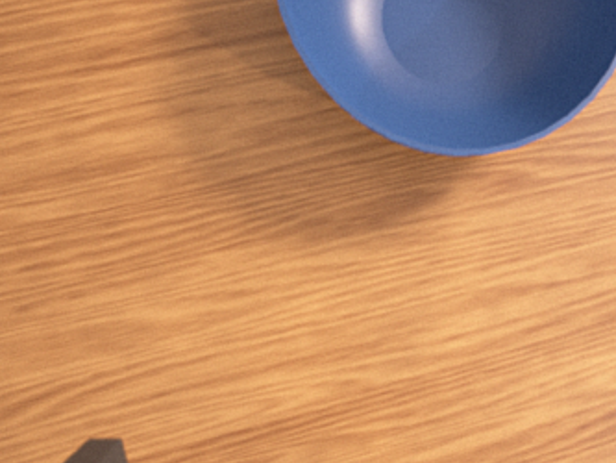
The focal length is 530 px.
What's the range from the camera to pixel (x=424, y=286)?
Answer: 12.6 inches
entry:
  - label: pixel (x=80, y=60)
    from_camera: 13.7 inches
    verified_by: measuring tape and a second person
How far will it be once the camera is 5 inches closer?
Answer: 8.7 inches
